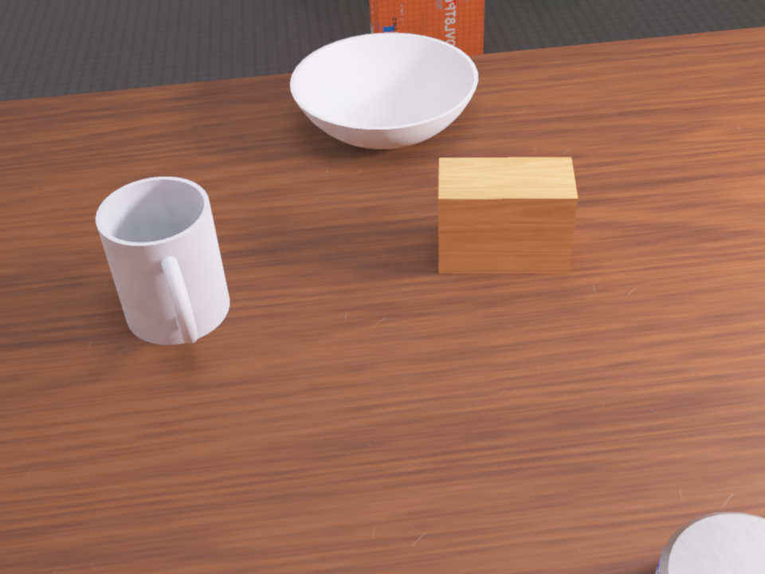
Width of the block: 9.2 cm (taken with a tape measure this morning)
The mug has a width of 6.9 cm.
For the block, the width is 9.2 cm.
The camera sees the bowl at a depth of 86.5 cm.
